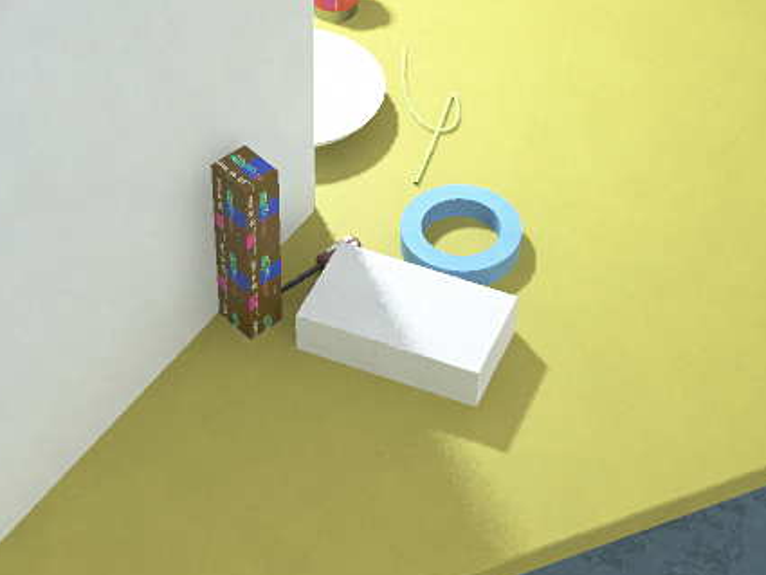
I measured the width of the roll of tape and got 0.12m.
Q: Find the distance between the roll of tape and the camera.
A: 2.14m
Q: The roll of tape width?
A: 0.12m
